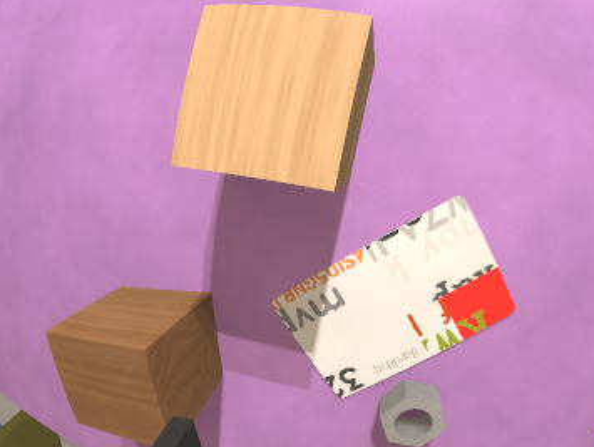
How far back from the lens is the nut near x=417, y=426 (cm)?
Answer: Approx. 13.5 centimetres
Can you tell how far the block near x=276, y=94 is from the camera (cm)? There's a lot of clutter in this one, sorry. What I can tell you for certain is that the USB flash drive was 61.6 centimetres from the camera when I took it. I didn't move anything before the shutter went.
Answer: Approx. 8.8 centimetres
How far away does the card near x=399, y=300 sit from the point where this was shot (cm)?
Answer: Approx. 13.4 centimetres
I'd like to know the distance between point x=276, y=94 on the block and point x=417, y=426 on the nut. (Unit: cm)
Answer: Approx. 14.1 centimetres
